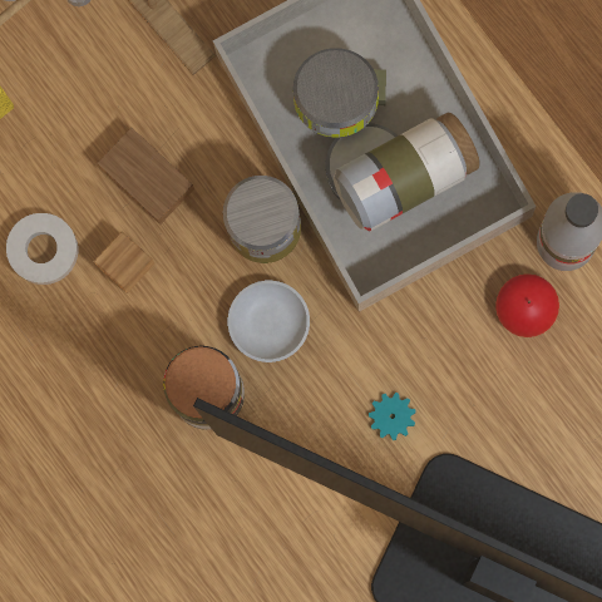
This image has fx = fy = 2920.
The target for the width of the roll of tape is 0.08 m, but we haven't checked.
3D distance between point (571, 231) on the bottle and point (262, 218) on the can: 0.3 m.
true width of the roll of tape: 0.07 m.
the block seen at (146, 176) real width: 0.05 m.
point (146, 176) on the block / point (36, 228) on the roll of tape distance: 0.12 m.
